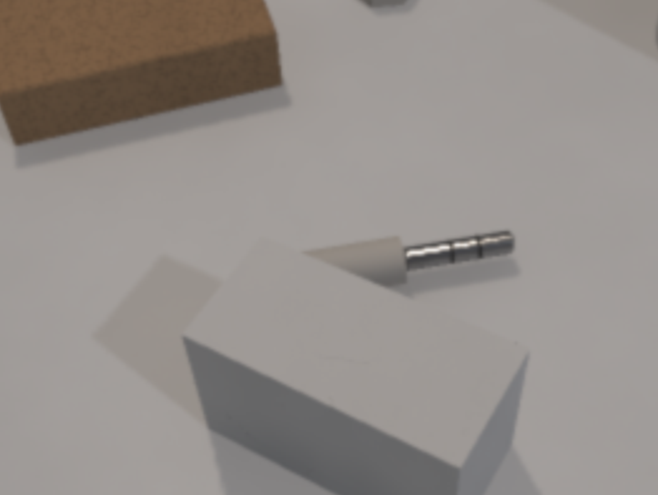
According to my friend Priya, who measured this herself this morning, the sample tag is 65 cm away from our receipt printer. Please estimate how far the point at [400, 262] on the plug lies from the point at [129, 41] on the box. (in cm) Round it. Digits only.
12

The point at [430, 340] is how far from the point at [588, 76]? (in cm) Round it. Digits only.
14

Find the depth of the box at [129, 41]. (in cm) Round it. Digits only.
32

